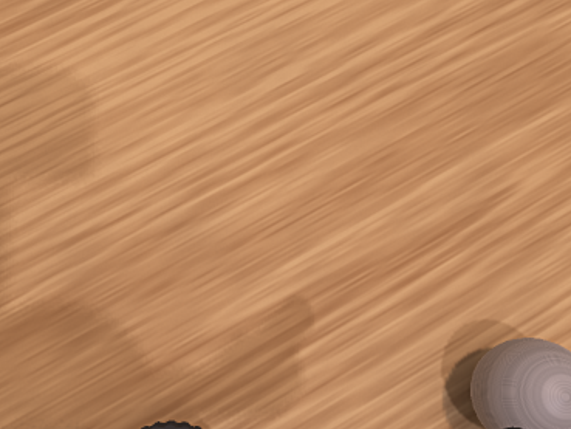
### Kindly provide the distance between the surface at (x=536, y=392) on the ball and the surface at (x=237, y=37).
The straight-line distance between the surface at (x=536, y=392) on the ball and the surface at (x=237, y=37) is 0.19 metres.

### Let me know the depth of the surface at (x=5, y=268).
Relative to the camera, the surface at (x=5, y=268) sits at a depth of 0.241 metres.

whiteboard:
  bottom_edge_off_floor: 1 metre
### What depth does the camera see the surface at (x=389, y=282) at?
The depth of the surface at (x=389, y=282) is 0.265 metres.

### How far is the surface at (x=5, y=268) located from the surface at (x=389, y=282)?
The straight-line distance between the surface at (x=5, y=268) and the surface at (x=389, y=282) is 0.162 metres.

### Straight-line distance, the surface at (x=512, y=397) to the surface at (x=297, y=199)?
The surface at (x=512, y=397) and the surface at (x=297, y=199) are 0.113 metres apart.

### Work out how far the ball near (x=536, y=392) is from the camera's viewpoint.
Seen from the camera, the ball near (x=536, y=392) lies at a depth of 0.221 metres.

